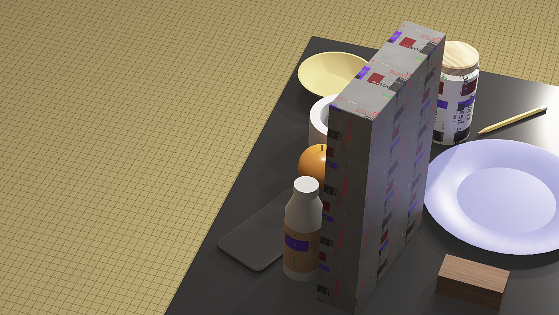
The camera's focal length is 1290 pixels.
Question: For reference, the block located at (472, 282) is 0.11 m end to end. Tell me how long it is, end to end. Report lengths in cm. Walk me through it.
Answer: True size ≈ 11.0 cm (from the question)
No estimate is needed, so the answer is 11.0 cm.
